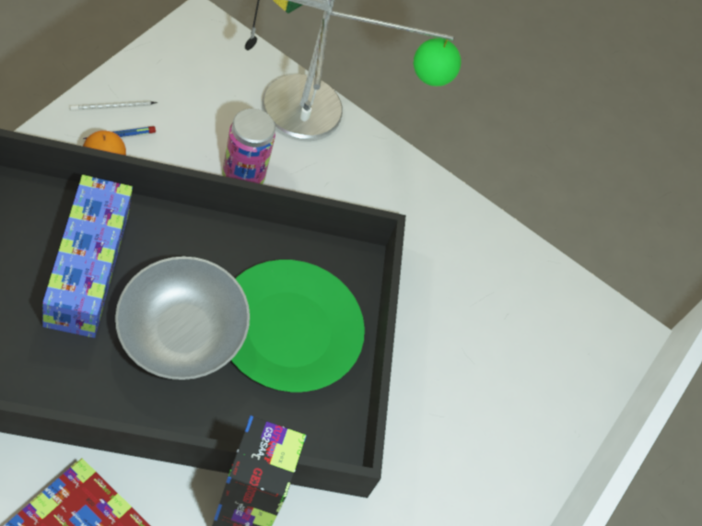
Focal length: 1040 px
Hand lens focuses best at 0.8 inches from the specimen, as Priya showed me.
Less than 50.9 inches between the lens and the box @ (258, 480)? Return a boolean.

True

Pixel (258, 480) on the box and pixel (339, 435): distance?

About 11 inches

